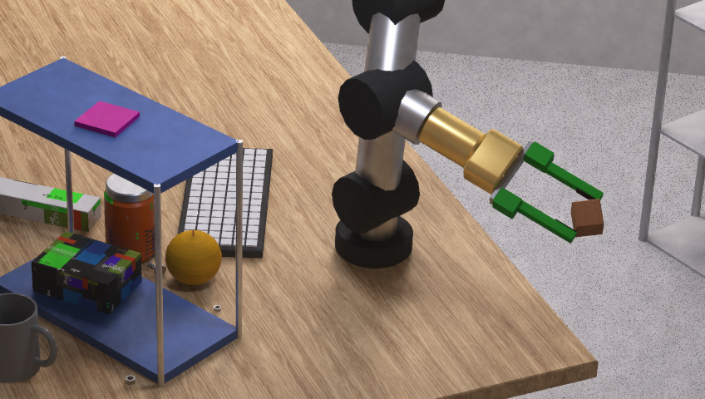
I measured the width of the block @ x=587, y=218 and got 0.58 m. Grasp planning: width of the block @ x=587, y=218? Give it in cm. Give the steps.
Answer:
0.58 m can't be right, so I'll go by the picture.
Distance ~ 285.0 cm
Edges: (572, 220), (602, 215)
Span in pixels = sqrt((602 - 572)**2 + (220 - 215)**2) = 30 px
Focal length ~ 2150 px
Actual span = distance * span in pixels / focal length = 285.0 * 30 / 2150 = 4.0 cm
